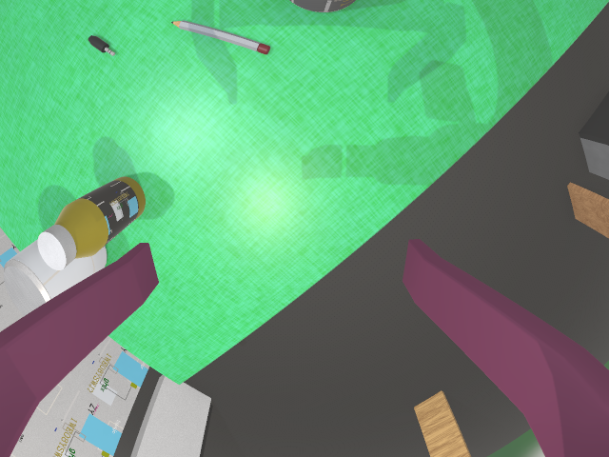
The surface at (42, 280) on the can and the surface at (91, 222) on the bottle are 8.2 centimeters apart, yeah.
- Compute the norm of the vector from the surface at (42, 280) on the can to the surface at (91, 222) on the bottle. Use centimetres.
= 8.2
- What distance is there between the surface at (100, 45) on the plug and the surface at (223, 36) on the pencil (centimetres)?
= 12.4
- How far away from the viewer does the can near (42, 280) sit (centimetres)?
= 17.1
